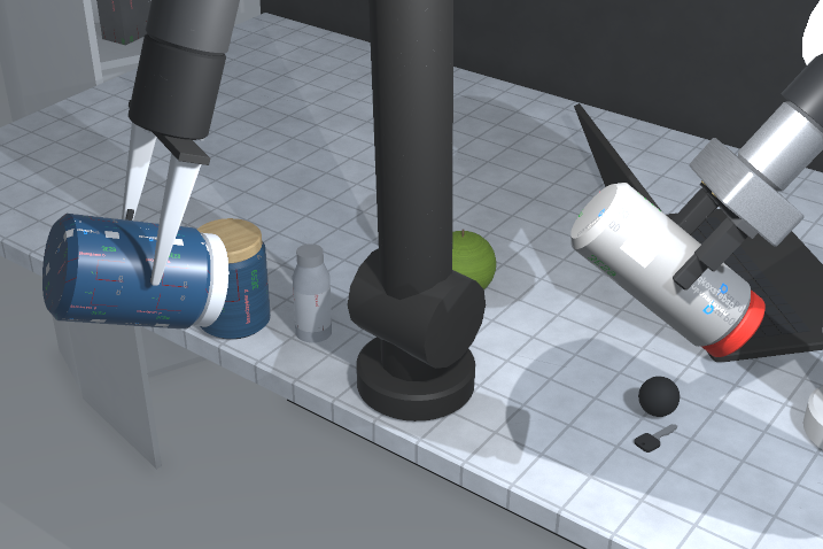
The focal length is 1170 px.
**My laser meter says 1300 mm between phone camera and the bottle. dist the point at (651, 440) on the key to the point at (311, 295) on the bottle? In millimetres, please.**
398

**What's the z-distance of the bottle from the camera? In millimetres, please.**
1300

